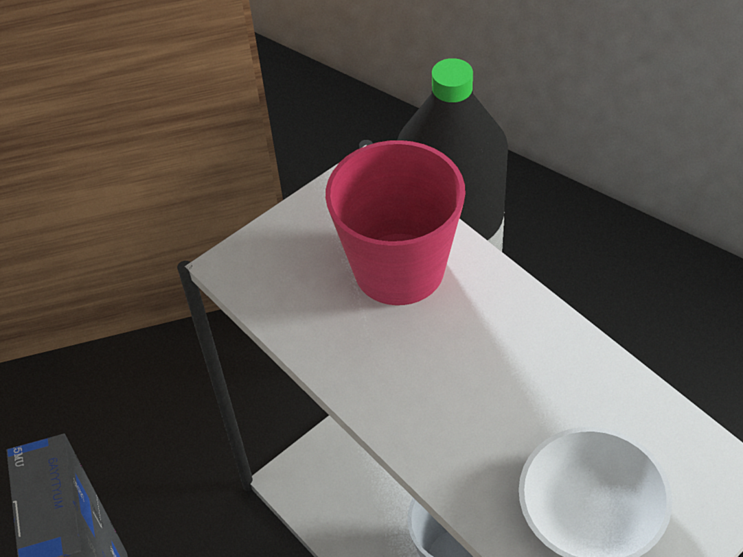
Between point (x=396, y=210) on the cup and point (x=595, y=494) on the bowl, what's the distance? 22.1cm
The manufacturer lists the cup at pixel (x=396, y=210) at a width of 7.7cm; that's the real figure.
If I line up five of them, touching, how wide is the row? 38.5cm
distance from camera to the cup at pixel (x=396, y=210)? 74cm
